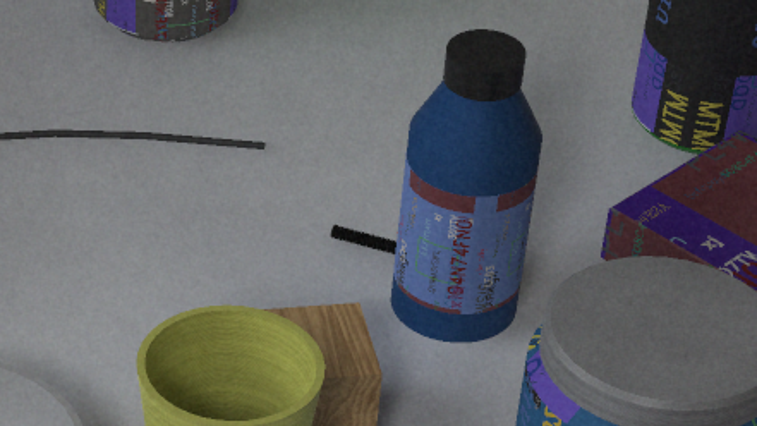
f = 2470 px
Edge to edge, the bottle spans 5 cm.
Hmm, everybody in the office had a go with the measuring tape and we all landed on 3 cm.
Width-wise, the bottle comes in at 3 cm.
